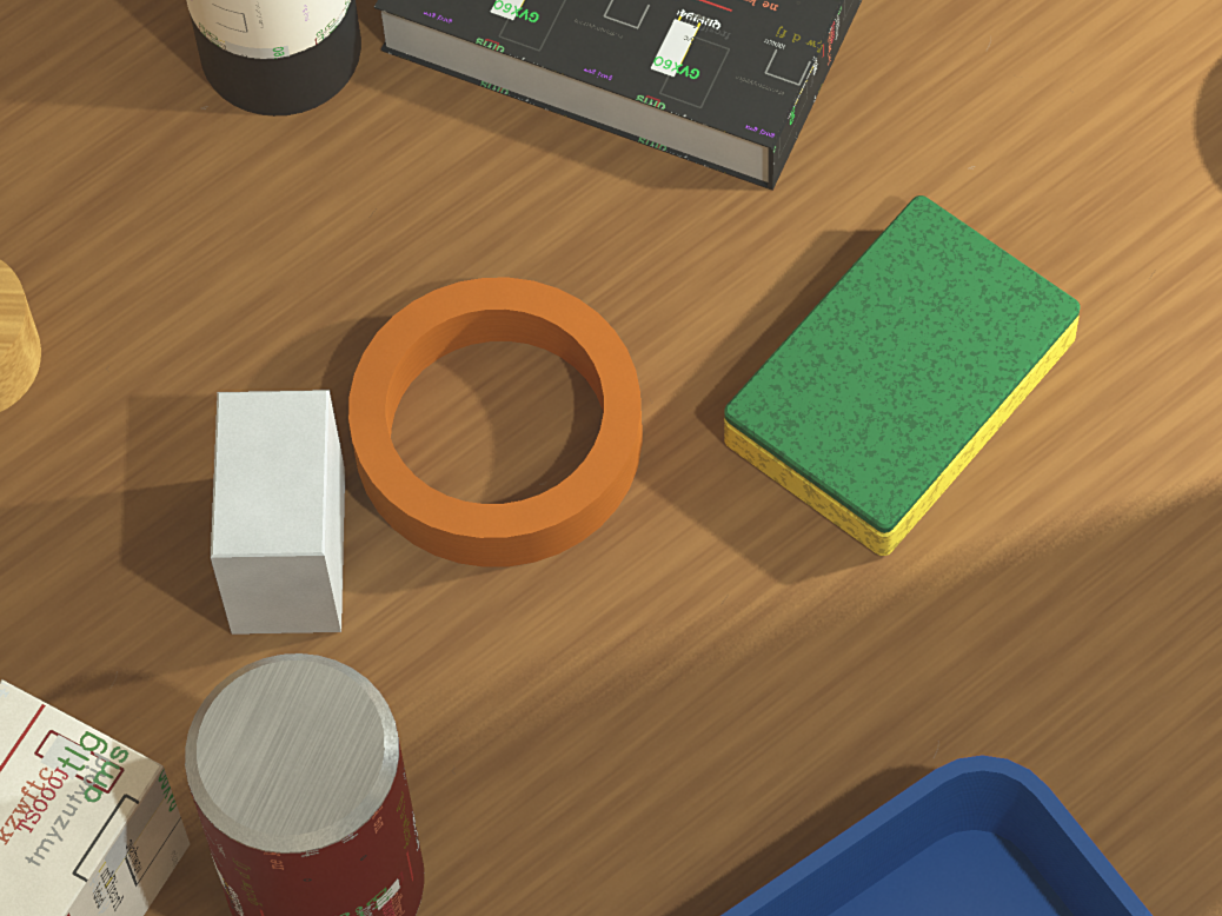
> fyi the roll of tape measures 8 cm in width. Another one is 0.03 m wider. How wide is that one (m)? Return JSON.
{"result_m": 0.11}
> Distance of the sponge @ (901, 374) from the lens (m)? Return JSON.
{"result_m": 1.11}
